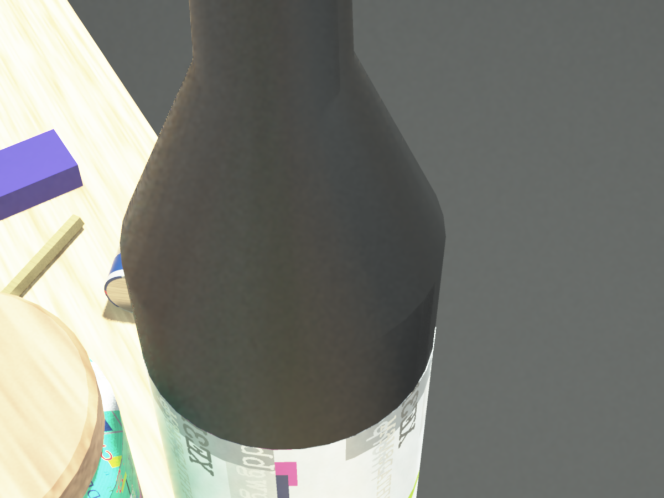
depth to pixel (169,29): 1.55 metres
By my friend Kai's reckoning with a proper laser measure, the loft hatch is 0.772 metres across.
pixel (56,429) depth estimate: 0.269 metres
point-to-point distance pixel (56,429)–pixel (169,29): 1.336 metres
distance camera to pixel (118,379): 0.458 metres
